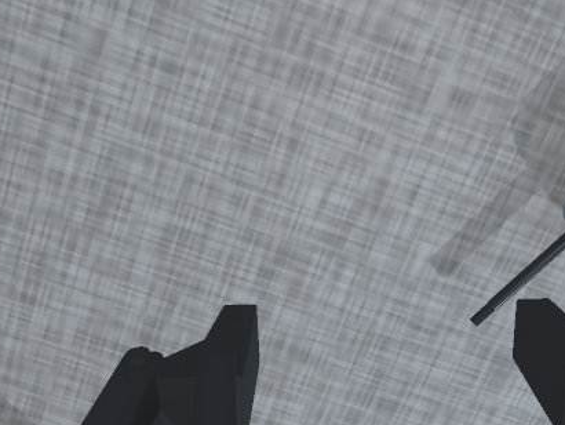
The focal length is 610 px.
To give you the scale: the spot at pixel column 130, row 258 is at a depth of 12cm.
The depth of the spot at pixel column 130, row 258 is 12cm.
